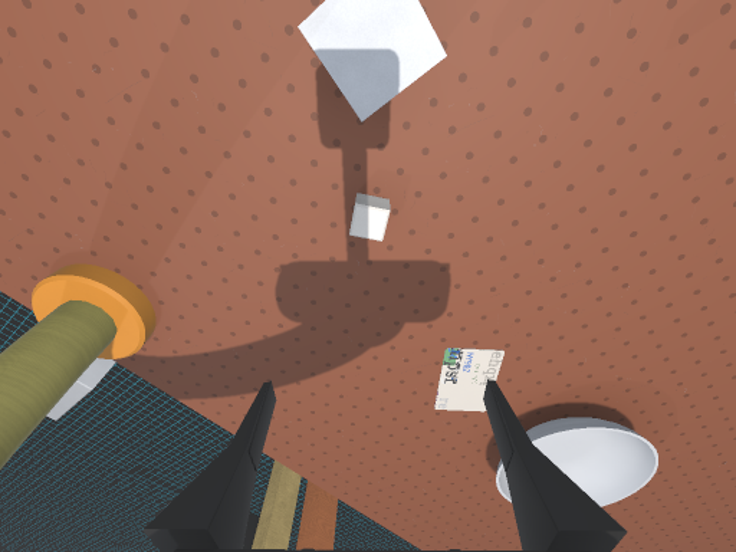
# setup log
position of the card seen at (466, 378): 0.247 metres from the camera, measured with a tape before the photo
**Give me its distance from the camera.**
0.247 metres

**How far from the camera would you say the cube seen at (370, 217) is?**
0.169 metres

